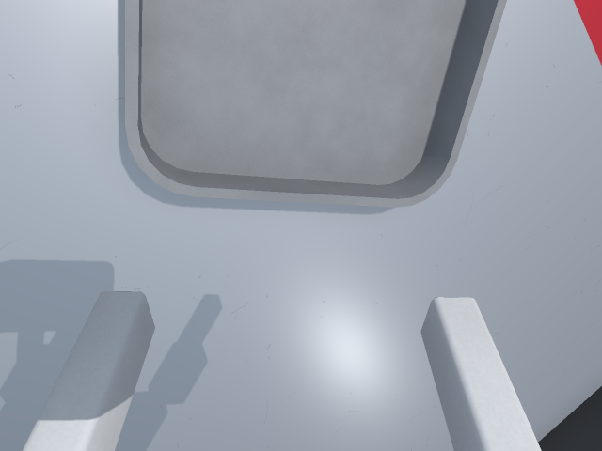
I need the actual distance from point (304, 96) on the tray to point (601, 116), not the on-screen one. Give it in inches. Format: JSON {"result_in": 12.1}
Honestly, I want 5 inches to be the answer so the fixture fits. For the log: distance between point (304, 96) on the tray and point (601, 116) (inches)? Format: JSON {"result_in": 12.1}
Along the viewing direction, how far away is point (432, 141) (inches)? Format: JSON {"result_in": 13.7}
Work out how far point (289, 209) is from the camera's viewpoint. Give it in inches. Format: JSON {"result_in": 13.6}
